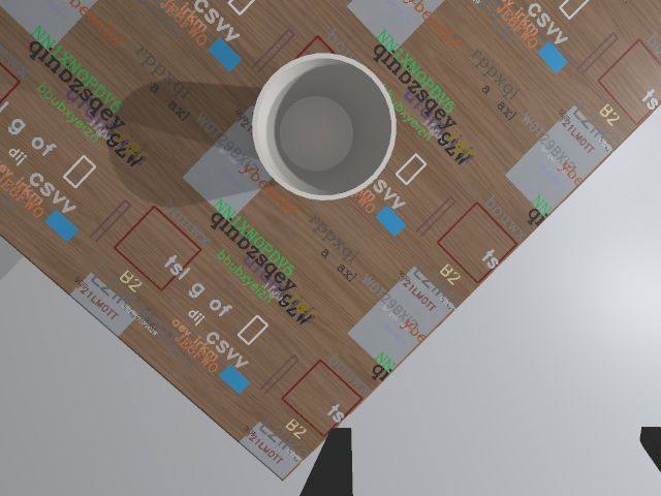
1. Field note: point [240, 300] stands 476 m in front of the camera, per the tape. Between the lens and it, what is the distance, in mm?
About 476 mm, going by the photo. Is 476 m a typo?
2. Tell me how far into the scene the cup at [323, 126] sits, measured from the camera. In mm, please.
Maybe 458 mm.
